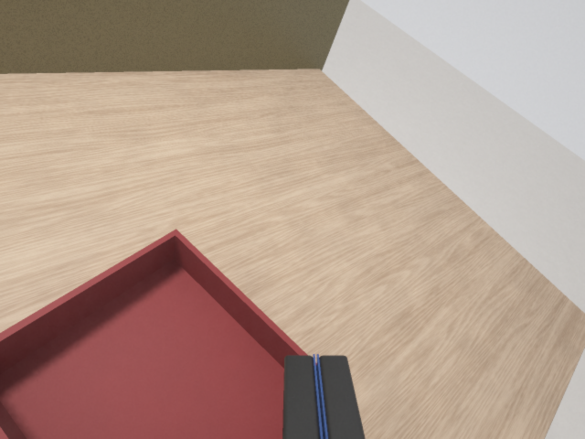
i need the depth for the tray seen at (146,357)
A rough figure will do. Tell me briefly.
Estimated at 28 centimetres.
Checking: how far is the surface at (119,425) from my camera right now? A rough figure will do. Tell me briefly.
Roughly 24 centimetres.
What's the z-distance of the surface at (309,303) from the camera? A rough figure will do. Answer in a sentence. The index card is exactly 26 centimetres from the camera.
The camera is 37 centimetres from the surface at (309,303).
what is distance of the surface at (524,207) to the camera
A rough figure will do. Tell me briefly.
Roughly 227 centimetres from the viewpoint.
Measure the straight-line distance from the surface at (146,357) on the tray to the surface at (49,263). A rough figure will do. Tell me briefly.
Estimated: 14 centimetres.
